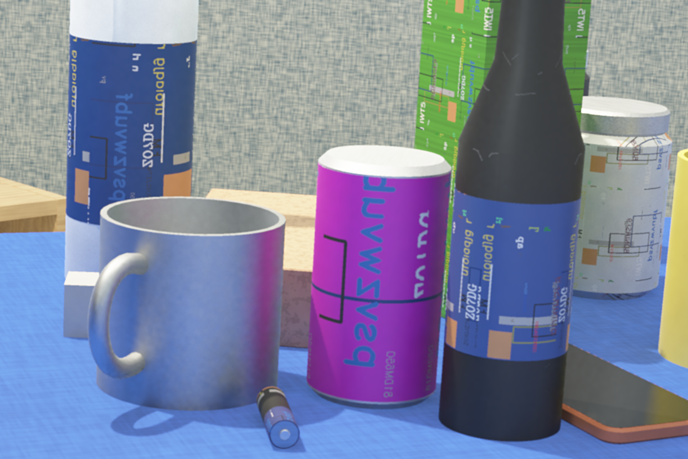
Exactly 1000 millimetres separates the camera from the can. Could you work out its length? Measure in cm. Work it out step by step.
Depth = 100.0 cm (given)
Endpoints: (368, 408), (386, 146)
Size in the image = √((386 - 368)² + (408 - 146)²) = 263 px
Focal length ≈ 1790 px
True size = depth · size in the image / focal length = 100.0 · 263 / 1790 = 14.7 cm
